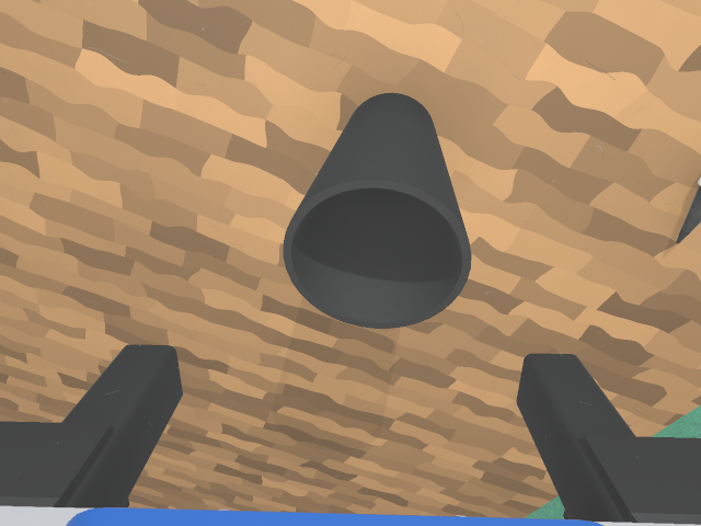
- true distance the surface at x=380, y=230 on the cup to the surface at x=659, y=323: 8.2 inches
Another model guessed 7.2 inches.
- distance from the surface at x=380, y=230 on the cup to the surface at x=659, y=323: 8.2 inches
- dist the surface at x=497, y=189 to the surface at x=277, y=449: 13.1 inches
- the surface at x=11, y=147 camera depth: 11 inches
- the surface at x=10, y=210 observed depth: 12.2 inches
